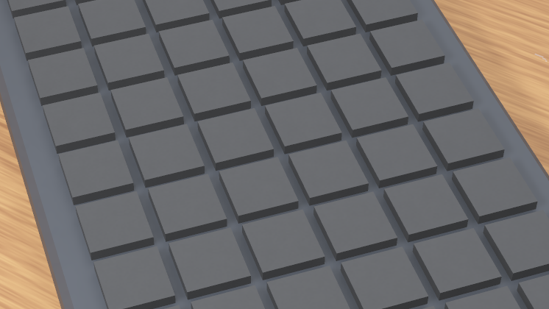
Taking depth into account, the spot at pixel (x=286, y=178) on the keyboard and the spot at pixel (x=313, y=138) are 0.6 inches apart.
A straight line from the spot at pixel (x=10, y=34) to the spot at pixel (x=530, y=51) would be 6 inches long.
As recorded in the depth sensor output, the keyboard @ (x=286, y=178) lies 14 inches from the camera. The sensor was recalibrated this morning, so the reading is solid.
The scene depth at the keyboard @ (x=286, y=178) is 14 inches.
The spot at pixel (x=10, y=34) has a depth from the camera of 15.6 inches.
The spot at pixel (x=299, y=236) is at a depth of 13.5 inches.
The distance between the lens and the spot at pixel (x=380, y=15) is 15.8 inches.
